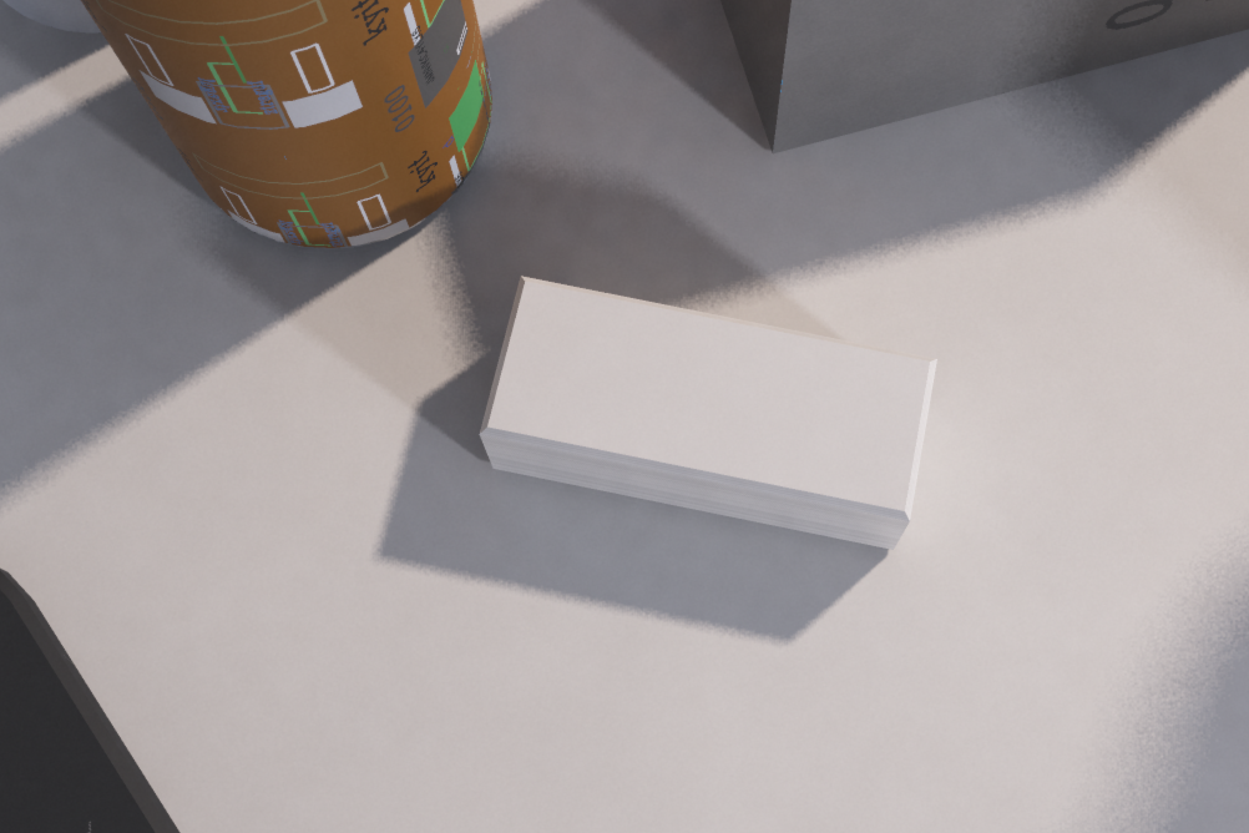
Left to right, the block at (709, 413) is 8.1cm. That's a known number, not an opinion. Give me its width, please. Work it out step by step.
True size = 8.1 cm (your figure)
There's nothing to calculate: the width is 8.1 cm.
